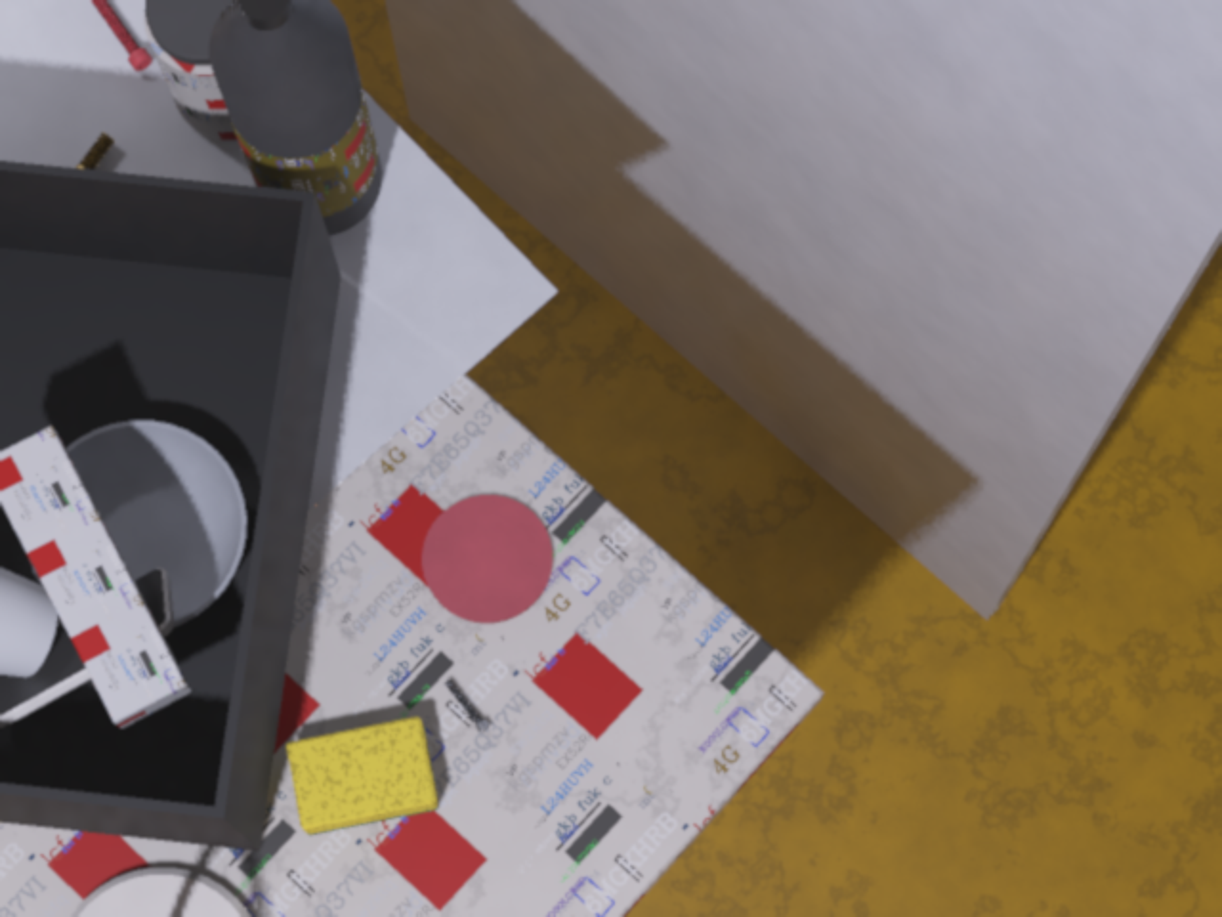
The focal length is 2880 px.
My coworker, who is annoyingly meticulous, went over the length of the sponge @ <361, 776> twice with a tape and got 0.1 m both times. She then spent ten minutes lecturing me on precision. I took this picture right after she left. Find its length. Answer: 0.1 m
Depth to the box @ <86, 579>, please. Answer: 2.01 m
